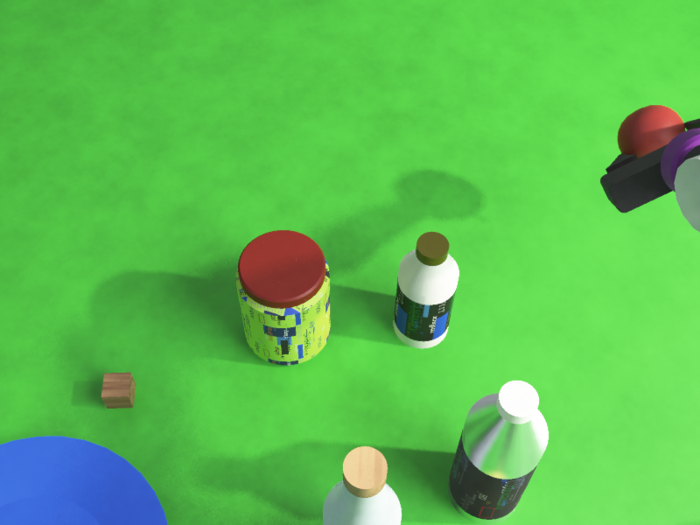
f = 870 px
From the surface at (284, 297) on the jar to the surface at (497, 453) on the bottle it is 237 millimeters.
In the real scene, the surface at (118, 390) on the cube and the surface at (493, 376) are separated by 371 millimeters, point to point.
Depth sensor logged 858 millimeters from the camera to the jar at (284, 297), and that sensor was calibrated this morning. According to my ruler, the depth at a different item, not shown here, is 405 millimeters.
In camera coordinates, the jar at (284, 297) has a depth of 858 millimeters.
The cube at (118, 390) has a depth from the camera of 915 millimeters.
